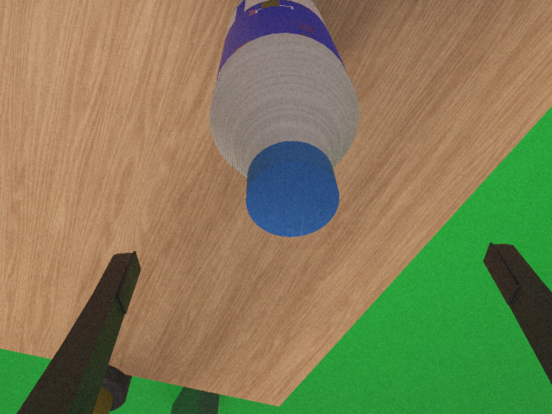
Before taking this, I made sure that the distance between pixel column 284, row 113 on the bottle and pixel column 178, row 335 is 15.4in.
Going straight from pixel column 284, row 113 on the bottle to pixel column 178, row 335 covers 15.4in.
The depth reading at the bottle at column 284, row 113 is 5.8in.
